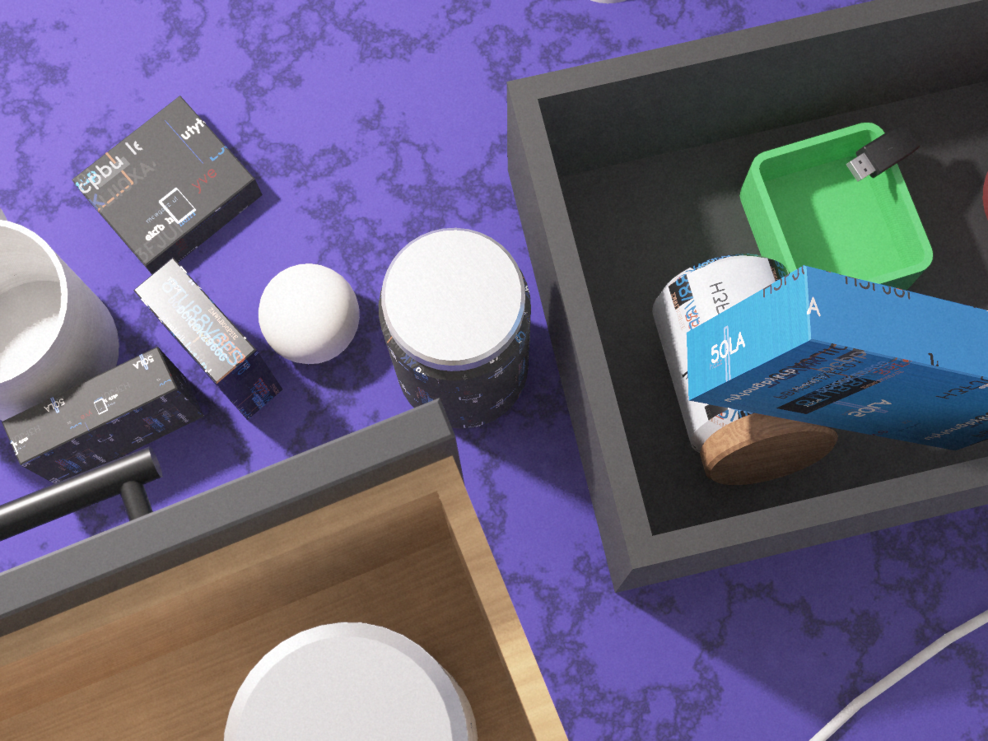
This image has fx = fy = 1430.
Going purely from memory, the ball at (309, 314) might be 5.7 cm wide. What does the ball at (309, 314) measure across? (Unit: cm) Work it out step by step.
Distance from the camera ≈ 79.6 cm
Endpoints: (260, 304), (357, 323)
Apparent size = sqrt((357 - 260)^2 + (323 - 304)^2) = 99 px
Physical size = distance from the camera * apparent size / focal length = 79.6 * 99 / 1430 = 5.5 cm
